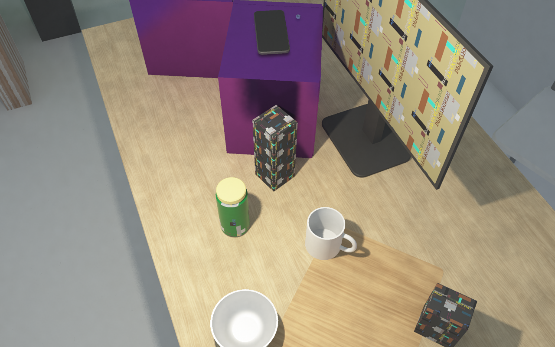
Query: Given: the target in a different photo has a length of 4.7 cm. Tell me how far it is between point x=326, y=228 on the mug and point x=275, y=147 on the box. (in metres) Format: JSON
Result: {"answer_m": 0.233}
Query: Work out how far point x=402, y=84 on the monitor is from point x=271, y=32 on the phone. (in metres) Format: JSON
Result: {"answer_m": 0.338}
